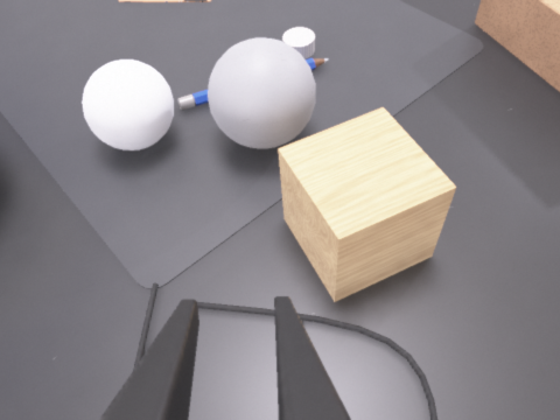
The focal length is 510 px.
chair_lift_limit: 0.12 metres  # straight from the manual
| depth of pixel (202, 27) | 0.418 metres. |
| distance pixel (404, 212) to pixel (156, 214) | 0.152 metres. |
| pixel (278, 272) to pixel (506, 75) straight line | 0.222 metres. |
